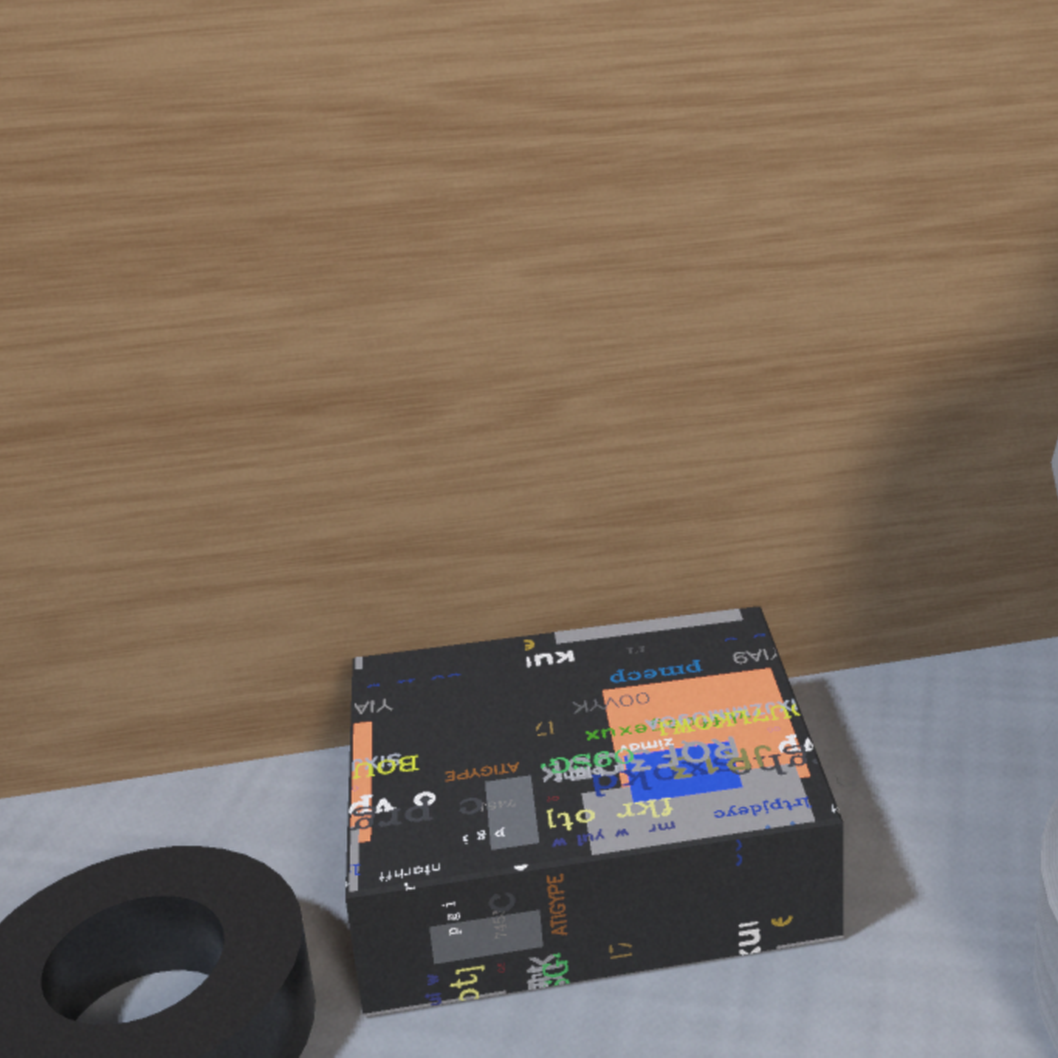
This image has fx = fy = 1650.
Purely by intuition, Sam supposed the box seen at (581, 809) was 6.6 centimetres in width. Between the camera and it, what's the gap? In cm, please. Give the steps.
True size: about 9.3 cm
Edges: (348, 838), (821, 766)
Apparent size = sqrt((821 - 348)^2 + (838 - 766)^2) = 478 px
Depth = focal length * true size / apparent size = 1650 * 9.3 / 478 = 32.1 cm
